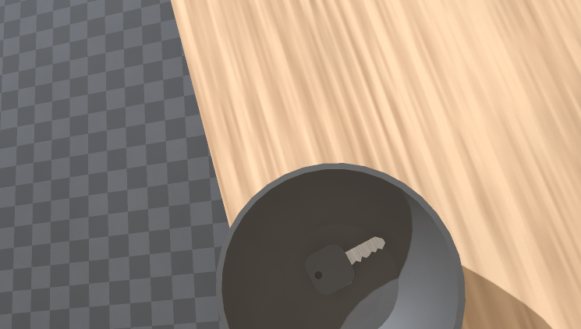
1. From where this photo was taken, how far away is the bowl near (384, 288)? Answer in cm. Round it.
24 centimeters
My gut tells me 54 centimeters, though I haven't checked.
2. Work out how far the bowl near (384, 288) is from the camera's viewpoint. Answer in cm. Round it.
24 centimeters
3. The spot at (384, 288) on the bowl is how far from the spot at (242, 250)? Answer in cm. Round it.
8 centimeters
